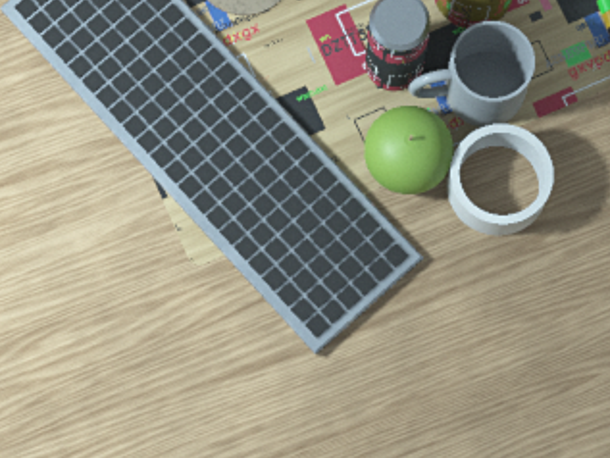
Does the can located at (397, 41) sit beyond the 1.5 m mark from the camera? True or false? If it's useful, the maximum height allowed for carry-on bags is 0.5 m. True.
